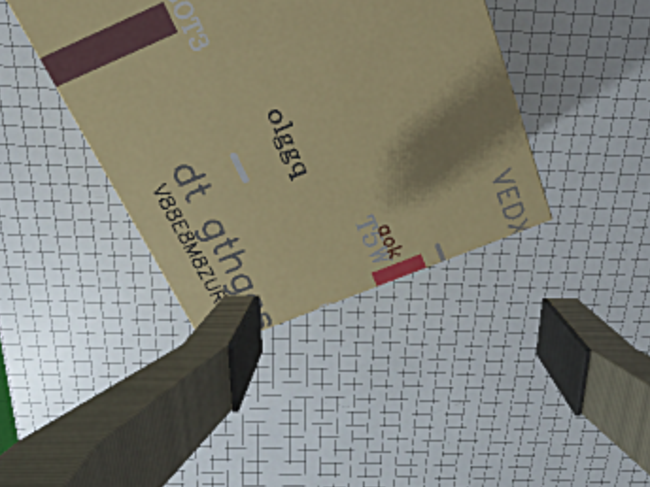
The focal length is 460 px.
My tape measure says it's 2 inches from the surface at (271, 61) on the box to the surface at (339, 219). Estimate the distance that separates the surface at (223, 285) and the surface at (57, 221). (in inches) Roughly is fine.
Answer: around 5 inches
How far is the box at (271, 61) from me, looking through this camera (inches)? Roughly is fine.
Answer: around 5 inches
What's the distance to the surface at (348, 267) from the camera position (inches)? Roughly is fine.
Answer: around 6 inches
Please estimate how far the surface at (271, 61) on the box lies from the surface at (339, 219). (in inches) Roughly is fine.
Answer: 2 inches
